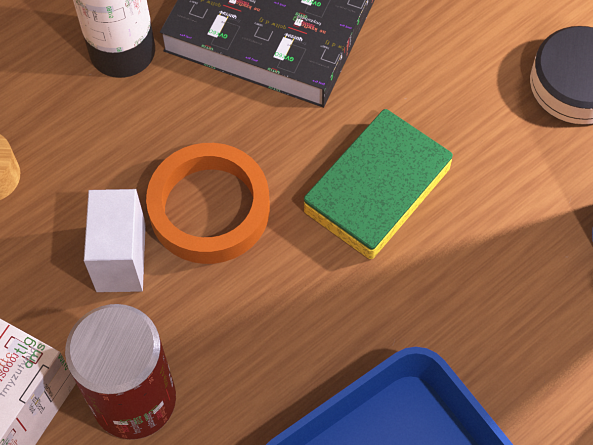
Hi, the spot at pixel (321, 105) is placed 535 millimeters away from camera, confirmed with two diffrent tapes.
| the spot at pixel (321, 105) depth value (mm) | 535 |
